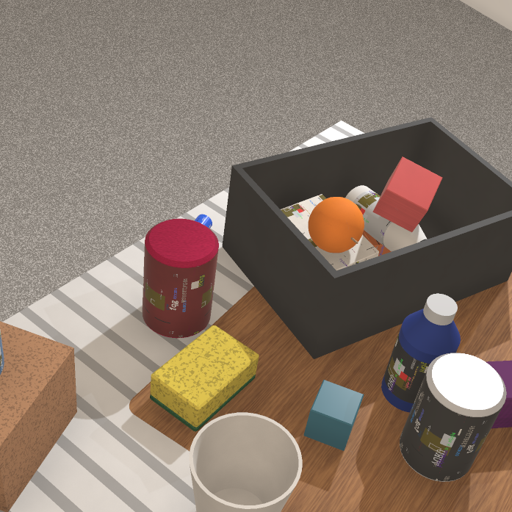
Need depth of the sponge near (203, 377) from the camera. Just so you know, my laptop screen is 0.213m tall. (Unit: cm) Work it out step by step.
True size ≈ 10.0 cm
Edges: (166, 410), (240, 342)
Size in the image = √((240 − 166)² + (410 − 342)²) = 100 px
Focal length ≈ 800 px
Distance = focal length × true size / size in the image = 800 × 10.0 / 100 = 80.0 cm
